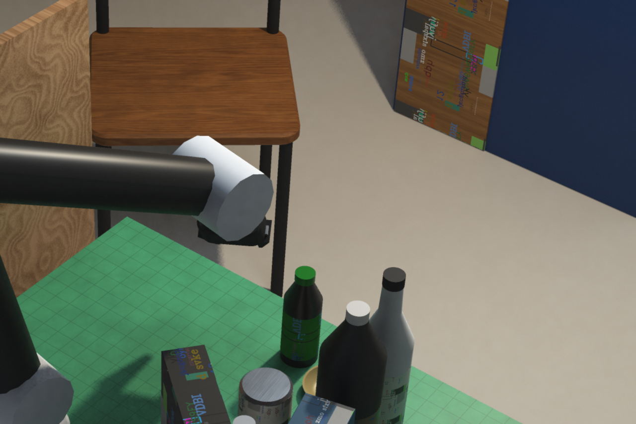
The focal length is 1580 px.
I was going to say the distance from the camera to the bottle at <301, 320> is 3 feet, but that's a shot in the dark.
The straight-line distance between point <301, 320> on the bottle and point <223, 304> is 0.7 feet.
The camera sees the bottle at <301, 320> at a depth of 7.5 feet.
